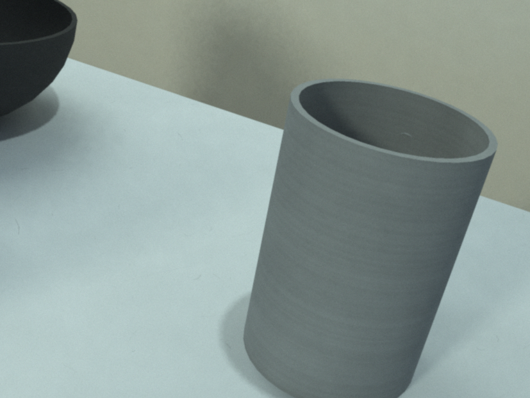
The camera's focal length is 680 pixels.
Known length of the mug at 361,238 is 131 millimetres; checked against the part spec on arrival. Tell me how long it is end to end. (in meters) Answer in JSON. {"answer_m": 0.131}
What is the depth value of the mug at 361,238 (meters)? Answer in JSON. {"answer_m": 0.227}
